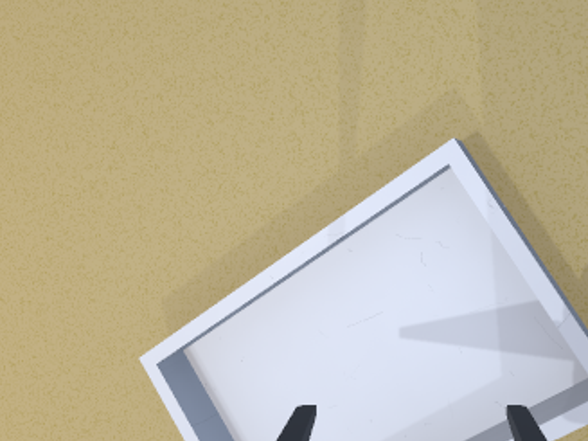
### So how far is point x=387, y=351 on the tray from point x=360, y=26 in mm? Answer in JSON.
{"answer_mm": 150}

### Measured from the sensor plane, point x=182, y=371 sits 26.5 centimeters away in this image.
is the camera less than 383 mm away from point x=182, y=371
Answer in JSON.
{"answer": true}

